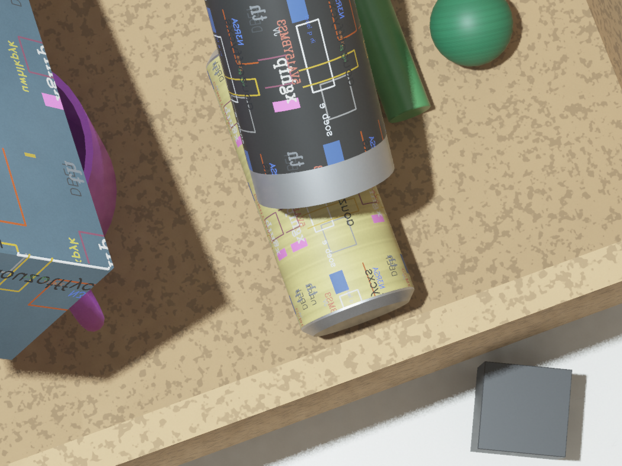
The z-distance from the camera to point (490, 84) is 881mm.
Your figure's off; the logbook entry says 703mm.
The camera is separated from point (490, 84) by 703mm.
